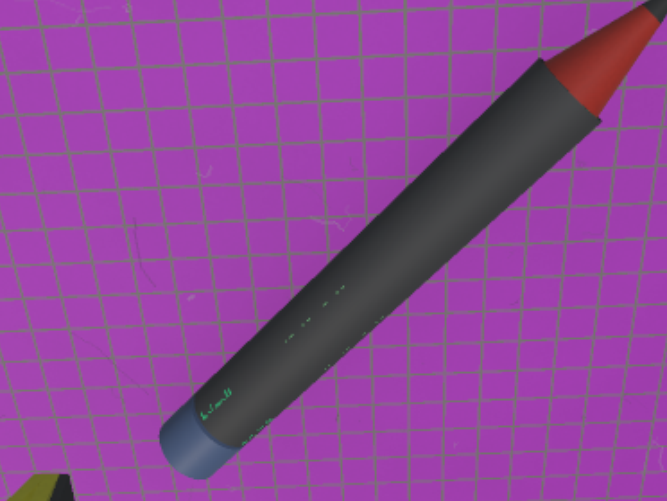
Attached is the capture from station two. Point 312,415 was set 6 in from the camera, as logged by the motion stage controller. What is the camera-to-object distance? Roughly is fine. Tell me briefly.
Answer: Depth: 6 in.
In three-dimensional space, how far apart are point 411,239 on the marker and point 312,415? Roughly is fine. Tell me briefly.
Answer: I get 2 in.
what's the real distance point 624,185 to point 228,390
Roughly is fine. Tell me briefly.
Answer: I get 3 in.
